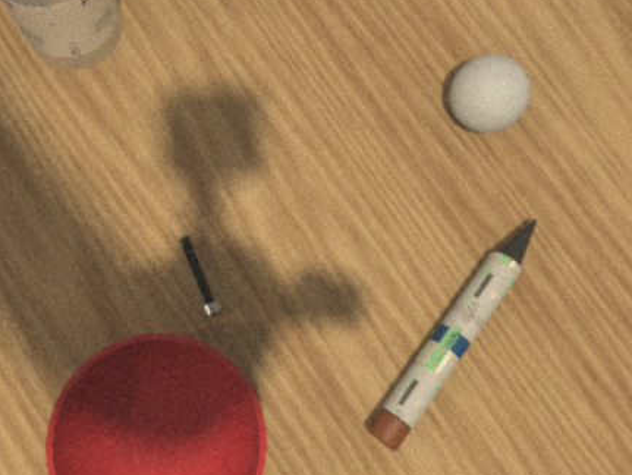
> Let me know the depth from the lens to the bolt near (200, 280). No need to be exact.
Approx. 33 centimeters
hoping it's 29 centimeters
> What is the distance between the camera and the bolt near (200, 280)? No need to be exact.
Approx. 33 centimeters
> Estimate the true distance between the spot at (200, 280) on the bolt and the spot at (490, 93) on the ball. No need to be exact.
Approx. 17 centimeters
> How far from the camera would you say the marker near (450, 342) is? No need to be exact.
Approx. 33 centimeters
